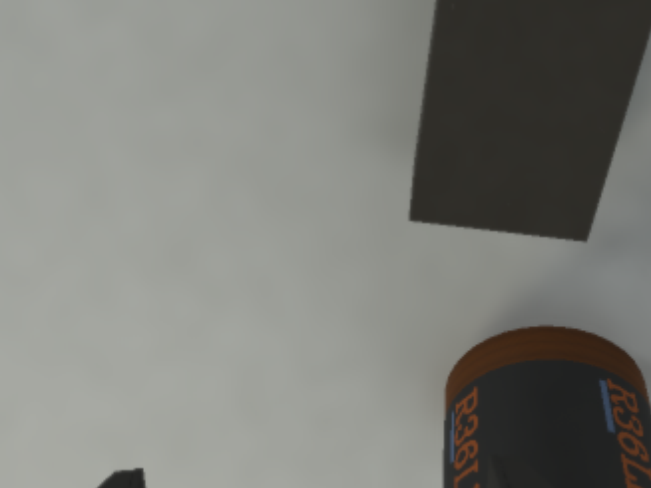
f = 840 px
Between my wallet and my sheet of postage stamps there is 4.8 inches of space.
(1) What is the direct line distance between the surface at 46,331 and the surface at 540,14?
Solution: 8.1 inches
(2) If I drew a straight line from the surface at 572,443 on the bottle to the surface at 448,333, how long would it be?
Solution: 2.3 inches
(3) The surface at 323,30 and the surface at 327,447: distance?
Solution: 6.6 inches
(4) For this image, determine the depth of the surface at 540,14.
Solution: 7 inches
